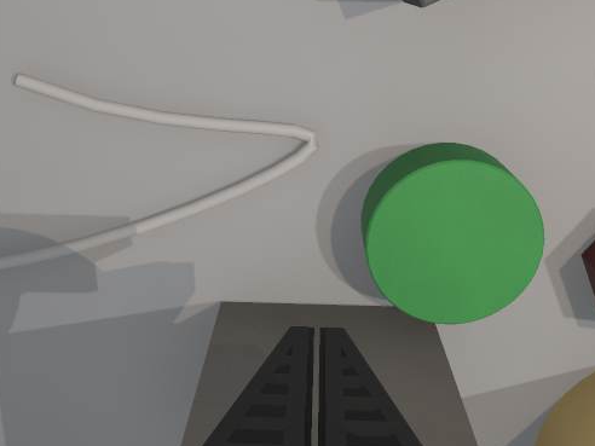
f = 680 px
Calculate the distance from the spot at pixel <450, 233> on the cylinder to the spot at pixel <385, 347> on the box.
0.04 m
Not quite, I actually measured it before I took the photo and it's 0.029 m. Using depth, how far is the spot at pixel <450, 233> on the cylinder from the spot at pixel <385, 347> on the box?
0.029 m
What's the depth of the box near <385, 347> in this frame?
0.151 m
